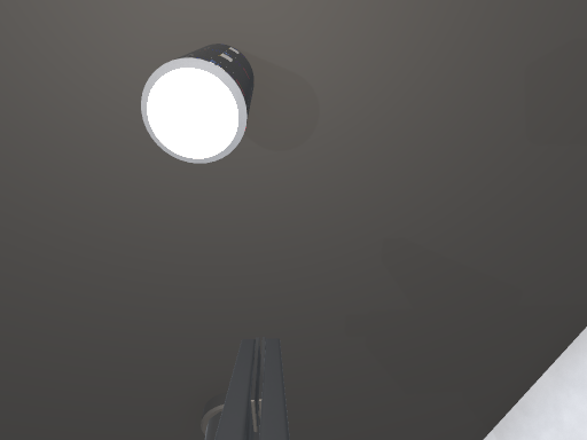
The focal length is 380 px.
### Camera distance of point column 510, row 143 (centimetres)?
34.9

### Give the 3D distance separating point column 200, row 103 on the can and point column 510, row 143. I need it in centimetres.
29.7

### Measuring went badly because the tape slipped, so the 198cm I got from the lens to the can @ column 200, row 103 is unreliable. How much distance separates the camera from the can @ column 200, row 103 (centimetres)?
18.6

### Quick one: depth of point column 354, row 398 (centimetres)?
50.4

